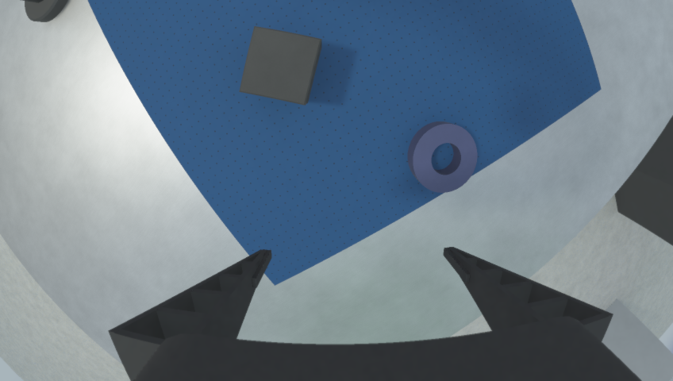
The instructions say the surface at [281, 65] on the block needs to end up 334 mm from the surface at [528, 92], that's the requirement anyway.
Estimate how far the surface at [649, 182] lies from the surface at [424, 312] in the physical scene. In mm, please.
I get 1278 mm.
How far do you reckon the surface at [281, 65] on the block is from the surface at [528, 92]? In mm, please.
It's about 262 mm.
